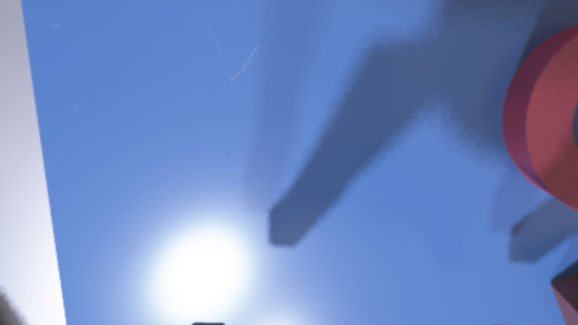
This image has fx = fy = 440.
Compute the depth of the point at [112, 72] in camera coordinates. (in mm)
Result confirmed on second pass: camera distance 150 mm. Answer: 150 mm.
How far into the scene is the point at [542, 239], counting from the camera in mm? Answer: ~141 mm.
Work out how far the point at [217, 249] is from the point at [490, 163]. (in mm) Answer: ~99 mm.
